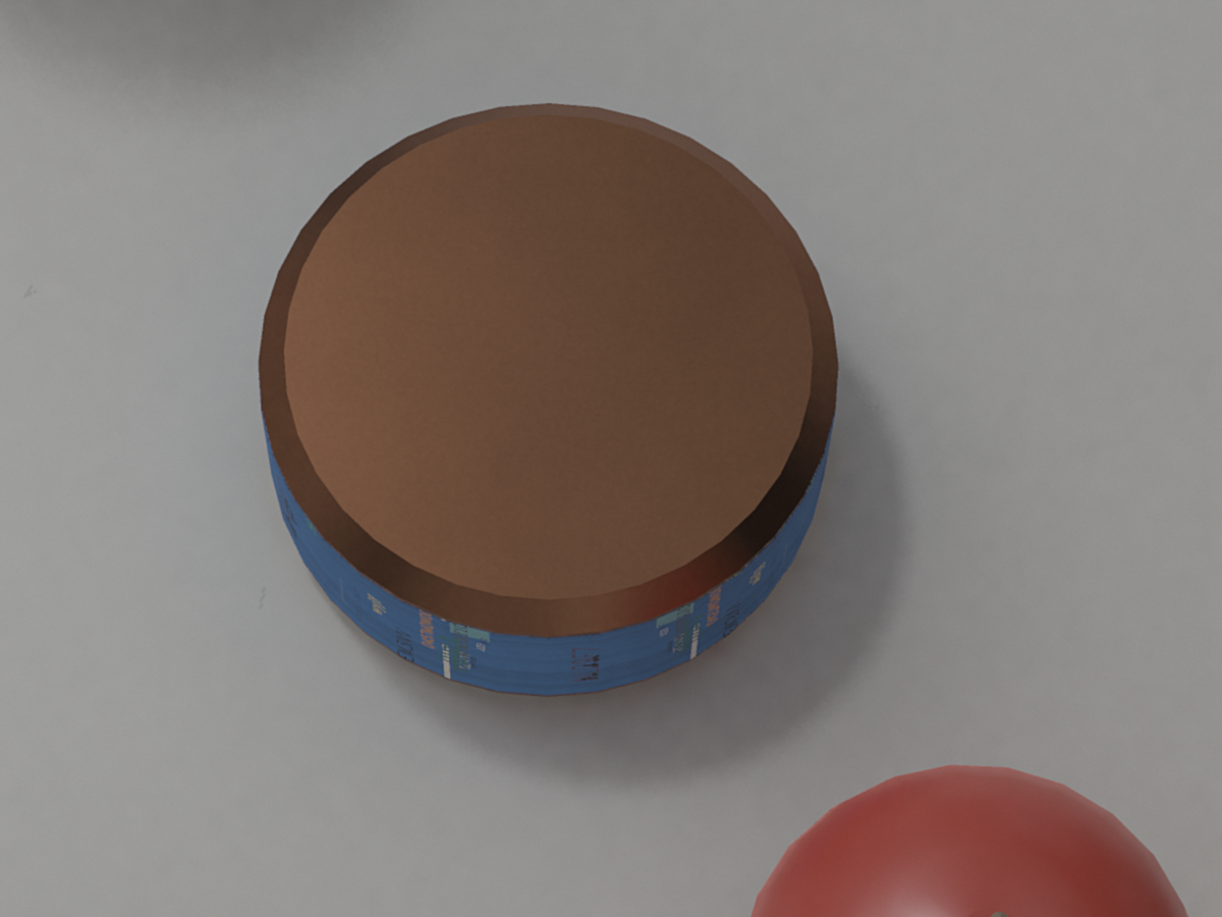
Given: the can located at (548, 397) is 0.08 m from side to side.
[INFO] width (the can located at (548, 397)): 0.08 m
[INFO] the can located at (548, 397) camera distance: 0.56 m
